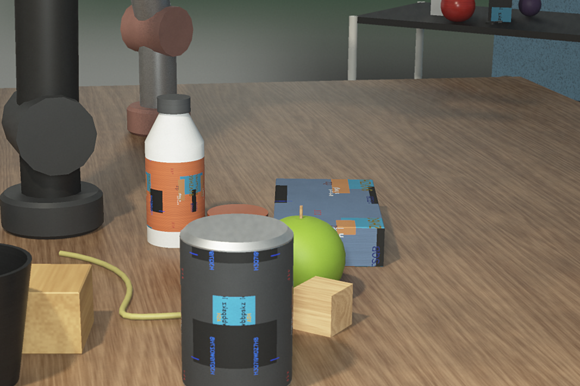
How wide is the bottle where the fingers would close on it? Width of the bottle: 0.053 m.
0.053 m, as you mentioned.
